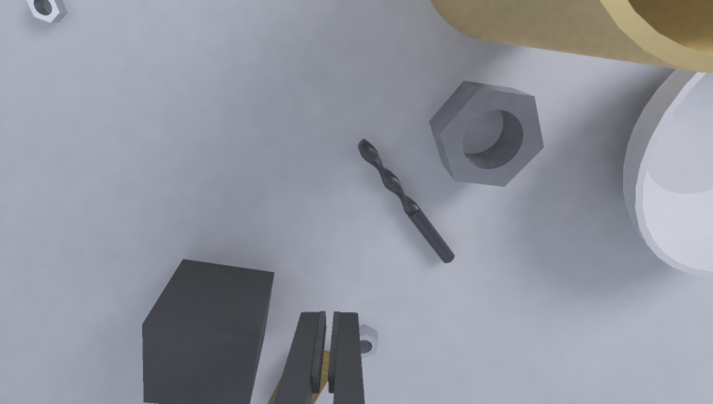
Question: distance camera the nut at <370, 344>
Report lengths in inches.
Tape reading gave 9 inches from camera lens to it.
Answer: 9 inches

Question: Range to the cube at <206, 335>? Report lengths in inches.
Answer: 6 inches

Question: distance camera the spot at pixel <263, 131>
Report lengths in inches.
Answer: 7 inches

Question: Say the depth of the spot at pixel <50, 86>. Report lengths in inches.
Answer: 6 inches

